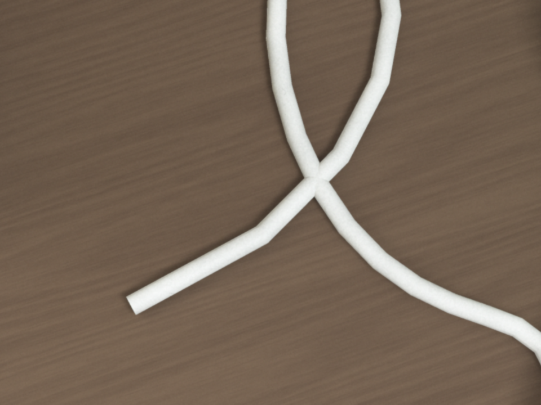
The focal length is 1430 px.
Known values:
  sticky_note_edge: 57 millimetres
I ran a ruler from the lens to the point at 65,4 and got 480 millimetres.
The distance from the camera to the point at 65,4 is 480 millimetres.
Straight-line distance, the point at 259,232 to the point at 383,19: 84 millimetres.
